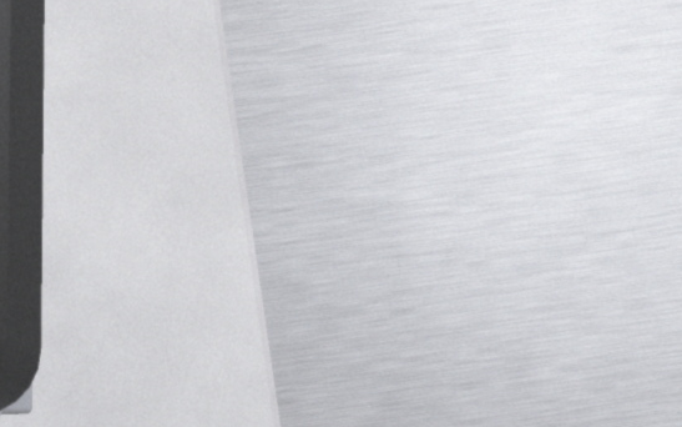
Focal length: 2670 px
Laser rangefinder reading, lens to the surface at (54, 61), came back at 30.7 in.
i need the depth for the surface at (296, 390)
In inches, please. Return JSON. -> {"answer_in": 66.2}
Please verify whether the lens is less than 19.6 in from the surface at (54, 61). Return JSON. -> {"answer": false}
